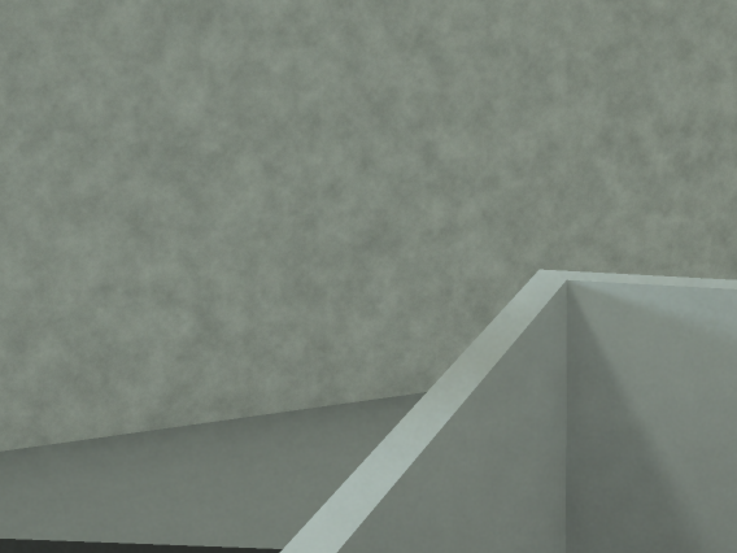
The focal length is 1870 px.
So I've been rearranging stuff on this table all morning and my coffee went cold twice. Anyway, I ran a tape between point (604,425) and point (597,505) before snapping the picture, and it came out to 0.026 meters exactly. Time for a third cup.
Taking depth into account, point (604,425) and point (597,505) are 0.026 meters apart.
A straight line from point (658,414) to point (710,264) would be 3.189 meters long.
